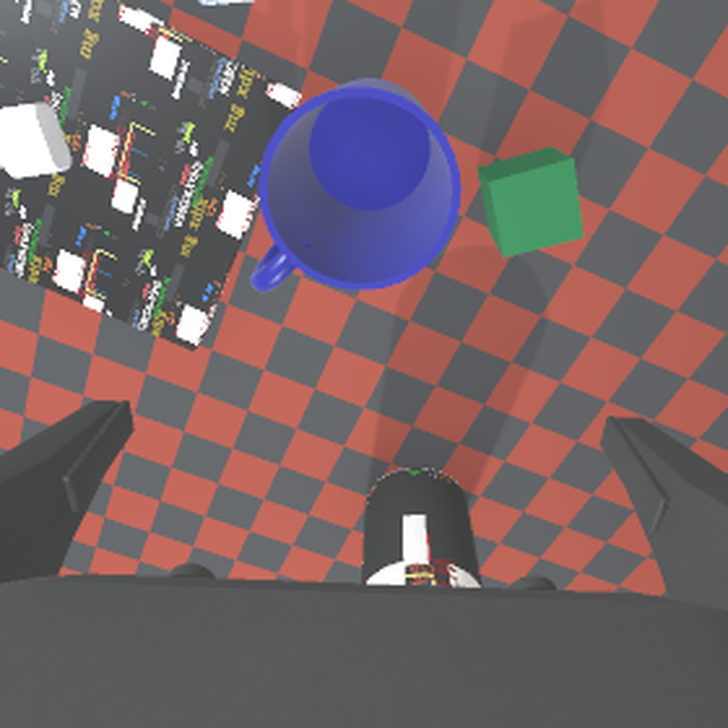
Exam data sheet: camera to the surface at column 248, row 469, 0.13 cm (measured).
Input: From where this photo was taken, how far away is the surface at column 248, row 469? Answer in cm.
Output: That 0.13 cm doesn't fit this picture. I'd estimate 39.3 cm.
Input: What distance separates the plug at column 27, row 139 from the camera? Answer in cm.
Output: 24.7 cm.
